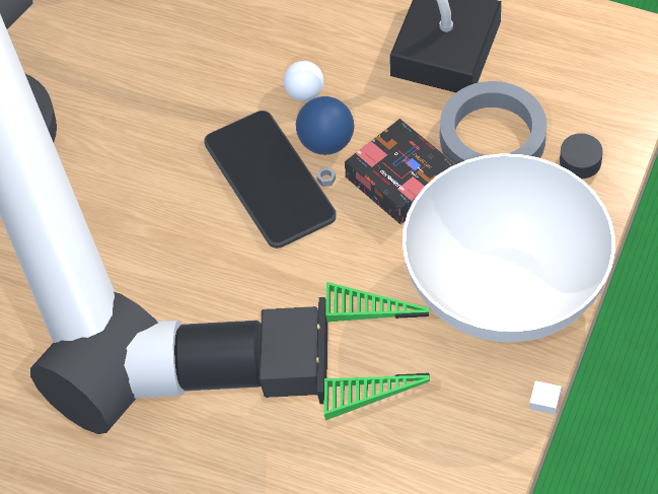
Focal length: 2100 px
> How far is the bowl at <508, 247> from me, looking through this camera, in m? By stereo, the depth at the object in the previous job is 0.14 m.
1.99
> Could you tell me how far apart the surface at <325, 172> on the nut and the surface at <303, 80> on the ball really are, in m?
0.1
